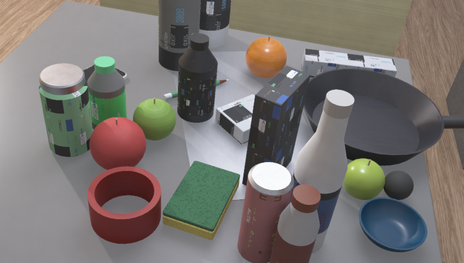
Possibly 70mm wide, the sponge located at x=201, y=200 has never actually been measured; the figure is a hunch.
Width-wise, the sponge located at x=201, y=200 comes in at 76mm.
